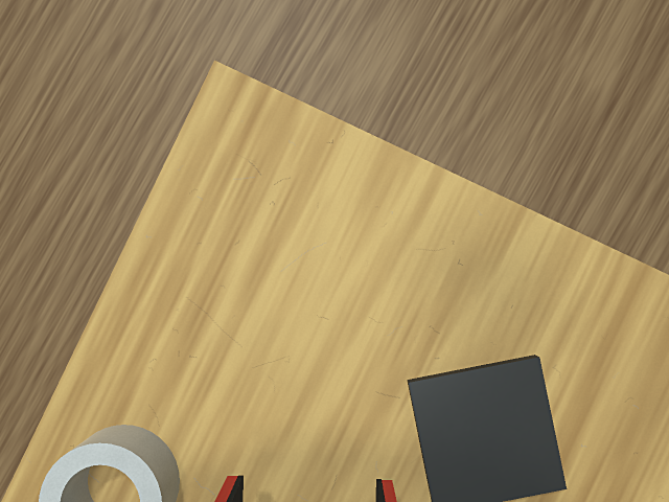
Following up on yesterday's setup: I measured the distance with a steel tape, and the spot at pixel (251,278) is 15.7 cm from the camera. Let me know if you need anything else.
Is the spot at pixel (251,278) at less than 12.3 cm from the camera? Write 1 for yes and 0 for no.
0
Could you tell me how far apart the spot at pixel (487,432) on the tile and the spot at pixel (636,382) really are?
about 5.7 cm
